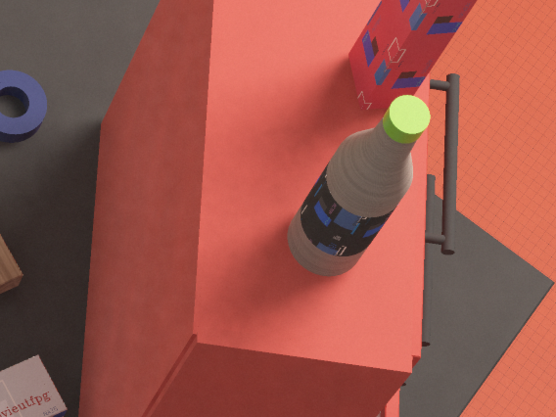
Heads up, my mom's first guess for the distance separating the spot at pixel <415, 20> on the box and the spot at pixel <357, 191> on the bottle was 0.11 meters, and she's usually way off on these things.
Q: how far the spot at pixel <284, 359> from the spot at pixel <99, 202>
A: 0.56 meters
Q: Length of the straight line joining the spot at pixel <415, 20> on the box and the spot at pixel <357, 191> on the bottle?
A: 0.15 meters
